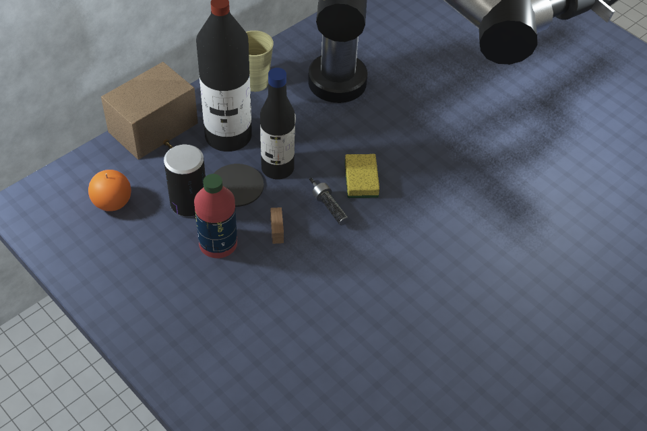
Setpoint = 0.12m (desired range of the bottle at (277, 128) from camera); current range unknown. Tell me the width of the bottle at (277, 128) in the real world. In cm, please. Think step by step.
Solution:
Depth: about 161.5 cm
Edges: (260, 123), (294, 123)
Size in pixels = 294 - 260 = 34 px
Focal length: about 950 px
Actual size = depth * size in pixels / focal length = 161.5 * 34 / 950 = 5.8 cm
